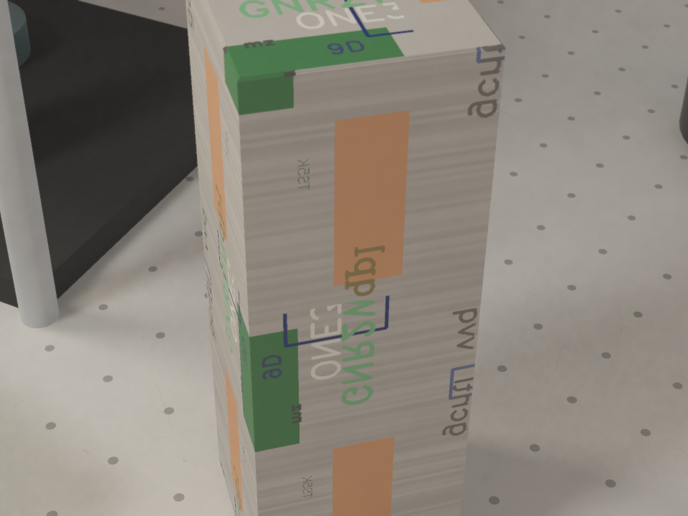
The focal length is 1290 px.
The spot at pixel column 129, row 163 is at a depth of 61.2 centimetres.
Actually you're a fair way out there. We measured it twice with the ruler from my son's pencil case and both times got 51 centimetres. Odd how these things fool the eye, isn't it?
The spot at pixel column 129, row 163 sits 51 centimetres from the camera.
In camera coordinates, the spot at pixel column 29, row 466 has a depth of 40 centimetres.
